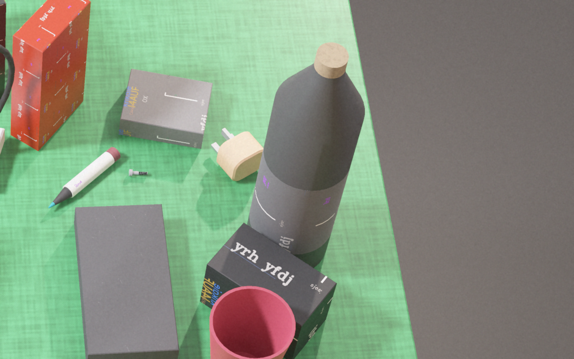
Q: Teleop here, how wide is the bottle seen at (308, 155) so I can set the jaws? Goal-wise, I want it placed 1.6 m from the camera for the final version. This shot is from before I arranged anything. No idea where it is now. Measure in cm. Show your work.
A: Depth ≈ 174.7 cm
Endpoints: (265, 138), (351, 163)
Span in the image = √((351 − 265)² + (163 − 138)²) = 90 px
Focal length ≈ 1800 px
Physical span = depth × span in the image / focal length = 174.7 × 90 / 1800 = 8.7 cm
